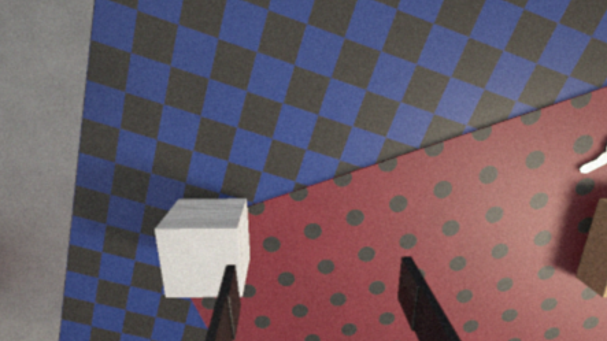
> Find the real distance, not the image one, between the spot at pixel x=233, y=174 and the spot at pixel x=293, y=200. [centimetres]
4.8
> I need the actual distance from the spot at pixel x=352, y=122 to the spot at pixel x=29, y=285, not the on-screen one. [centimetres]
130.3
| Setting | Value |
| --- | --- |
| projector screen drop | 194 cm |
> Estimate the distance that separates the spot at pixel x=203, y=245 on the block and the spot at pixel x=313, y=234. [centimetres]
8.9
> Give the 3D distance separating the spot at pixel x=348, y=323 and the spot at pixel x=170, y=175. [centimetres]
19.2
